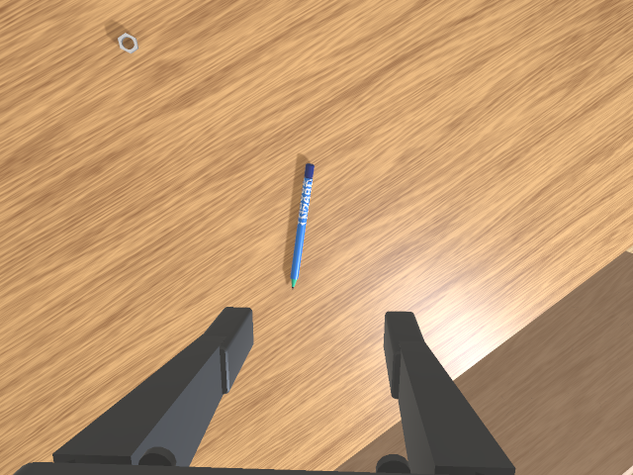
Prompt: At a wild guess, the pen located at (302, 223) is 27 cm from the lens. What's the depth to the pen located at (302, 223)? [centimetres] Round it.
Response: 31

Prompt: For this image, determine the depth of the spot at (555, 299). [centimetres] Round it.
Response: 46

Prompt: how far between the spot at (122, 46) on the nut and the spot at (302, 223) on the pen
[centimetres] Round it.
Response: 17

